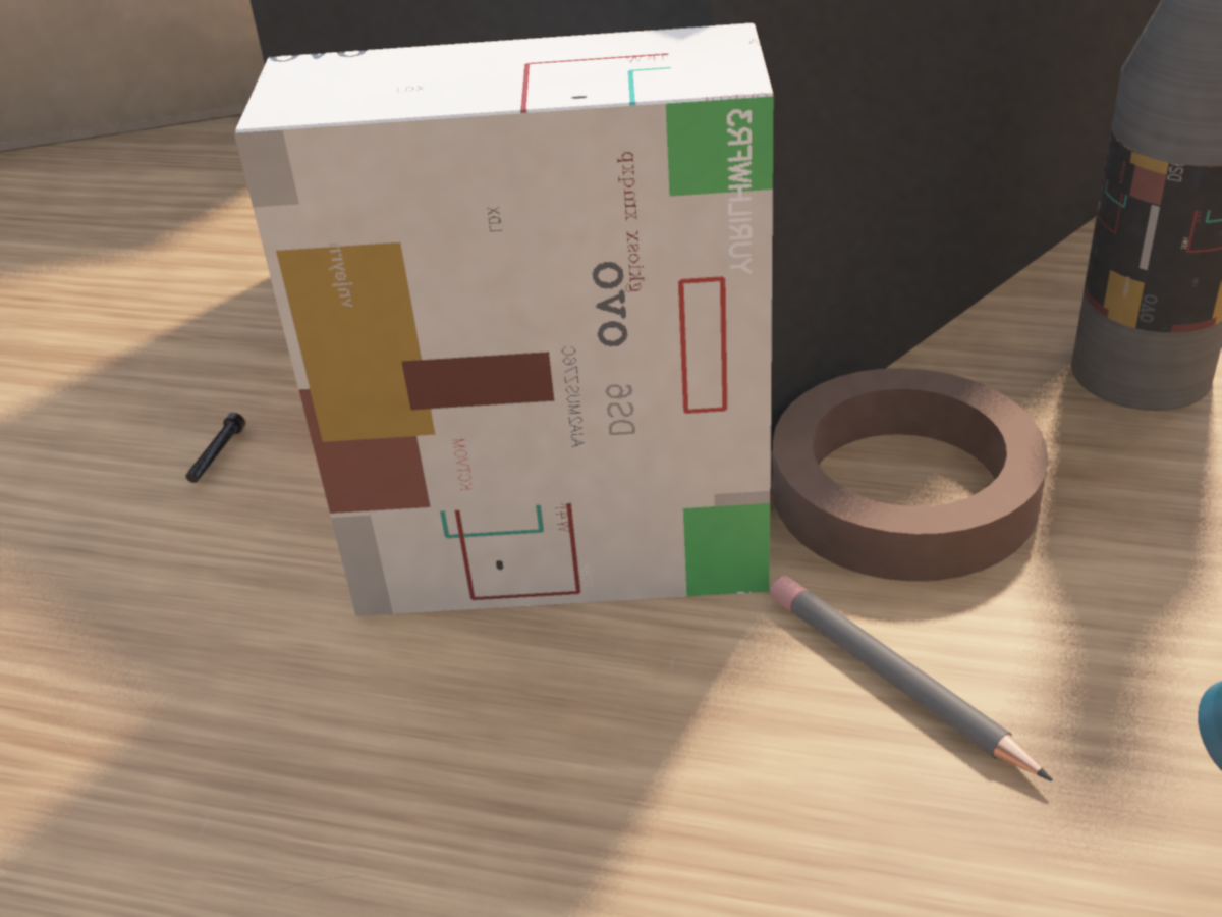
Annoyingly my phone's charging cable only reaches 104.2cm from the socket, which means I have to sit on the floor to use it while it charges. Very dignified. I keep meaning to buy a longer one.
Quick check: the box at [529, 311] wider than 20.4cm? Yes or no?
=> no
